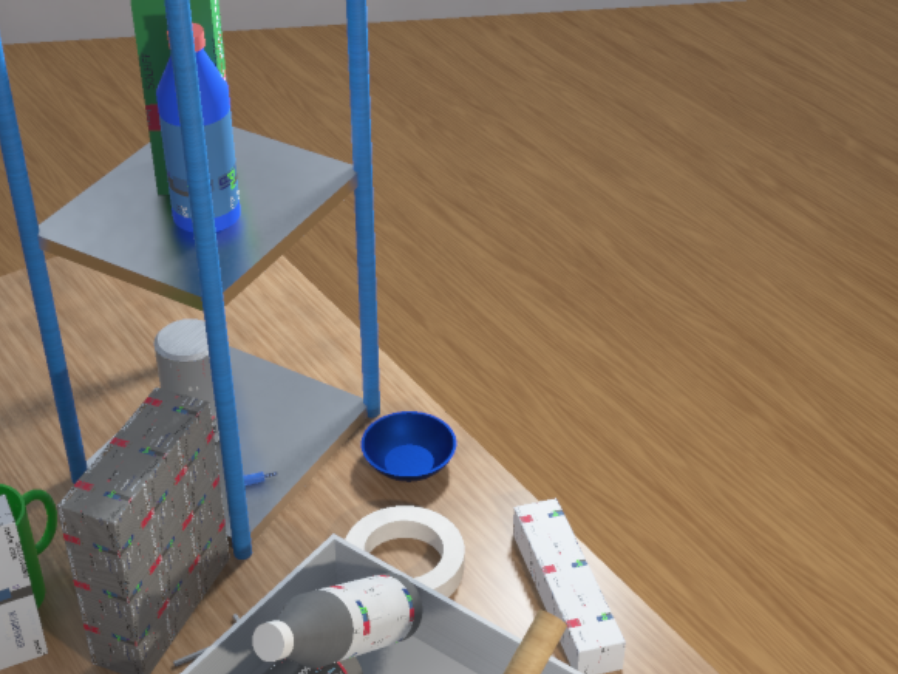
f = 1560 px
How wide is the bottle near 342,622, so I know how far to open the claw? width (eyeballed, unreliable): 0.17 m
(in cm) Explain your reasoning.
Distance from the camera ≈ 125.7 cm
Endpoints: (326, 588), (347, 657)
Size in the image = √((347 - 326)² + (657 - 588)²) = 72 px
Physical size = distance from the camera · size in the image / focal length = 125.7 · 72 / 1560 = 5.8 cm
